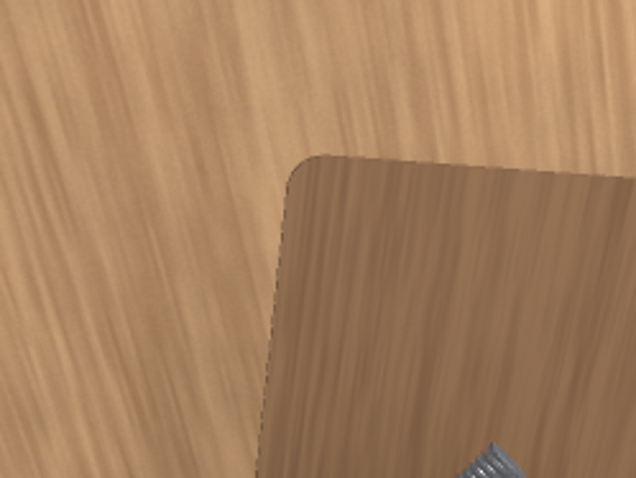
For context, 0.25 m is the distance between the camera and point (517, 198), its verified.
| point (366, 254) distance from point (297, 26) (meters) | 0.069 |
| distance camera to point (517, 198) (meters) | 0.25 |
